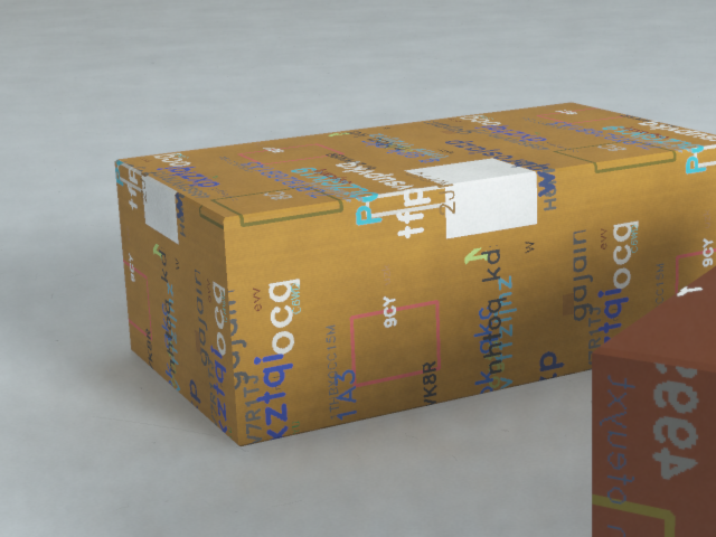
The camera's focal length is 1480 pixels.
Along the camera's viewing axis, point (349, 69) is 42.2 in out.
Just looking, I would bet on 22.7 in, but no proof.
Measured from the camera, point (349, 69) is 42.2 in away.
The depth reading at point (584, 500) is 13.7 in.
